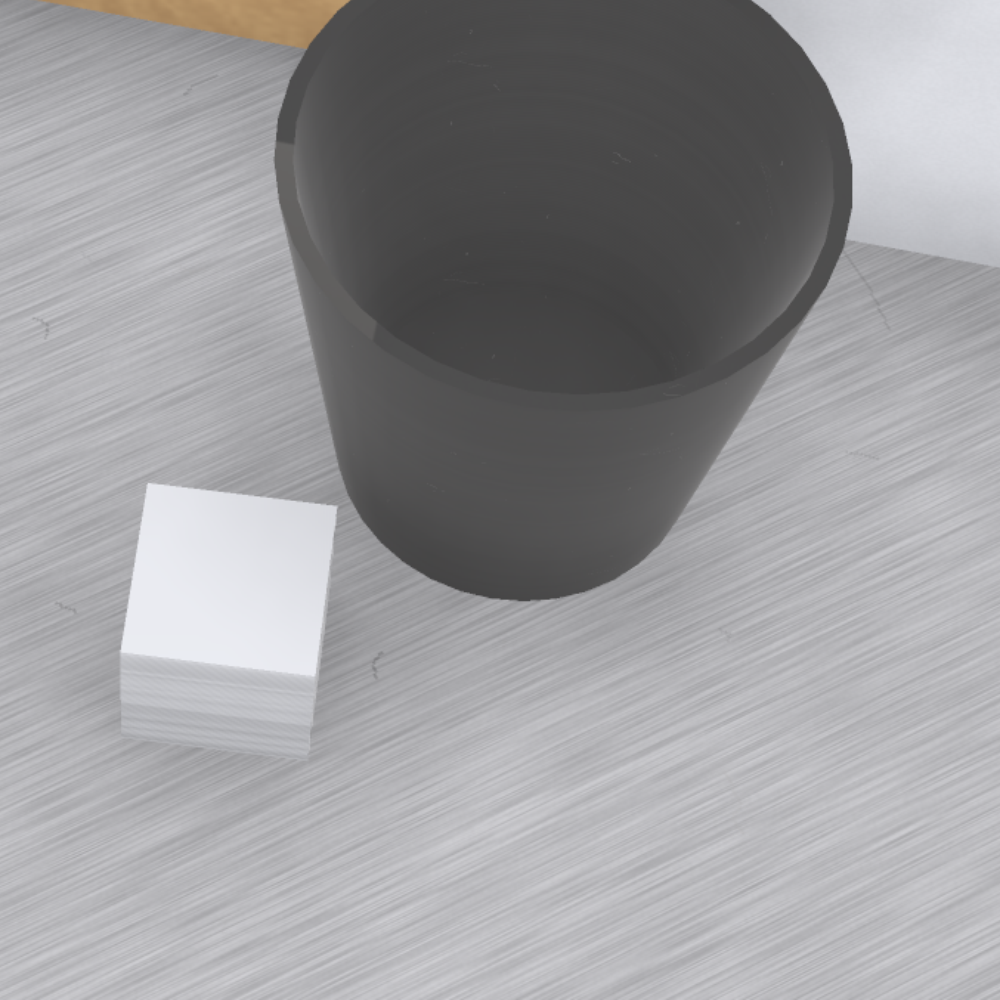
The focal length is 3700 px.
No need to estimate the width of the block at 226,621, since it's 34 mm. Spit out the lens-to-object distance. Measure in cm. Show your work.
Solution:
True span ≈ 3.4 cm (as stated)
Endpoints: (127, 609), (322, 633)
Span in pixels = √((322 - 127)² + (633 - 609)²) = 196 px
Distance from the camera = focal length × true span / span in pixels = 3700 × 3.4 / 196 = 64.2 cm
